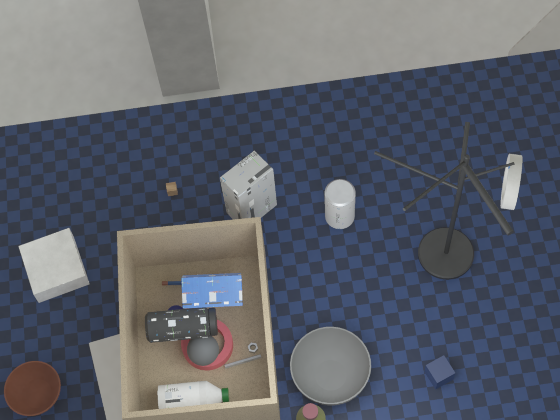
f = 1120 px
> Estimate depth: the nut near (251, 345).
Roughly 7.8 ft.
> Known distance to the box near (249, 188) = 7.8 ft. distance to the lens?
7.8 ft.
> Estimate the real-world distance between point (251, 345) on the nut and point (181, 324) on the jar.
Roughly 0.6 ft.
